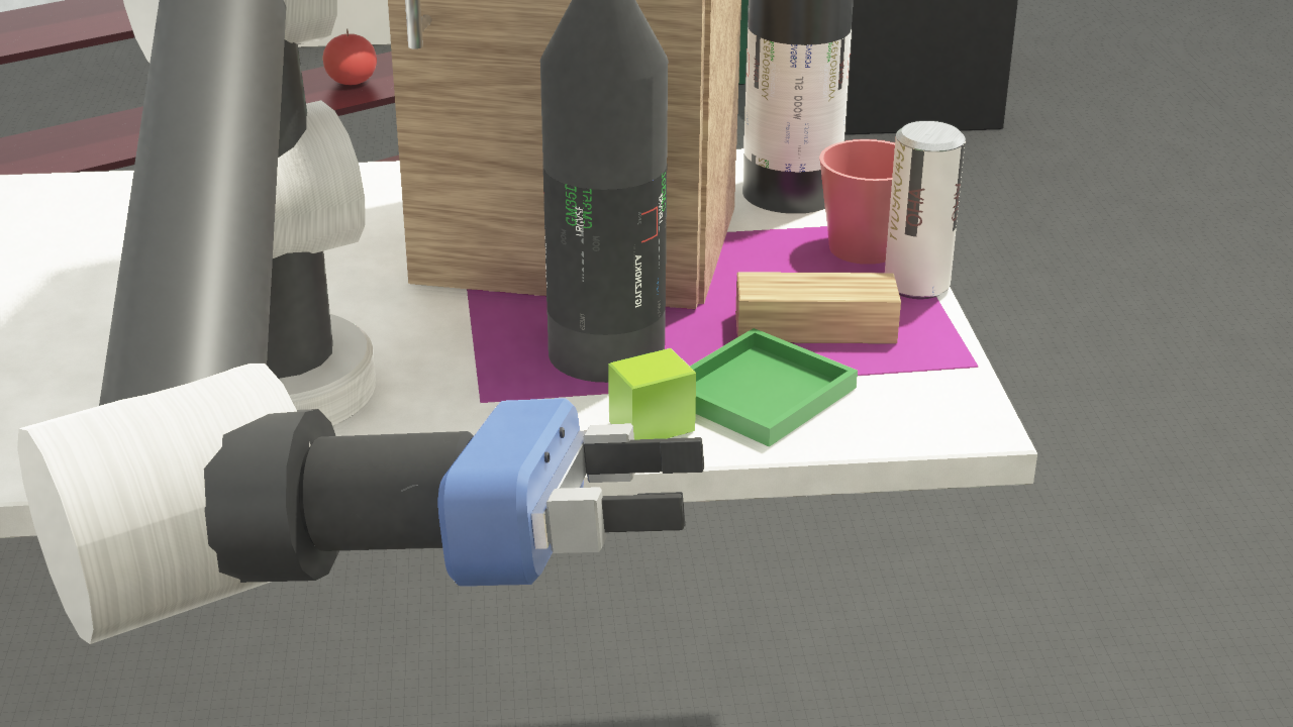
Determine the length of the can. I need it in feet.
~0.5 ft
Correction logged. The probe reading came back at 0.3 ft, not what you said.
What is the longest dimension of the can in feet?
0.3 ft
